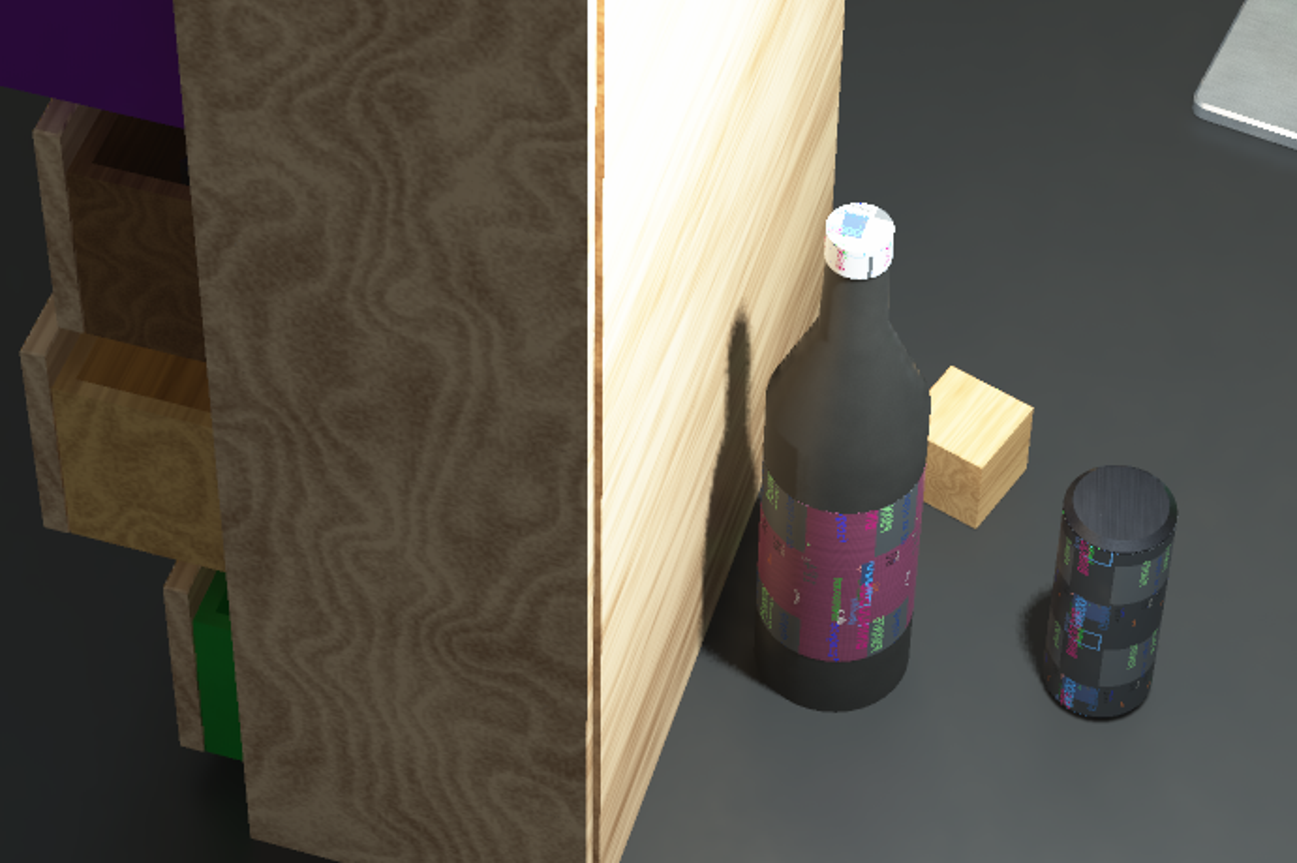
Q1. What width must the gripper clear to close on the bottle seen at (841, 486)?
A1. 7 cm

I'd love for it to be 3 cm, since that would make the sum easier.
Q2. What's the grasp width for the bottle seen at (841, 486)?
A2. 7 cm

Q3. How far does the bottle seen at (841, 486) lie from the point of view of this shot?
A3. 196 cm

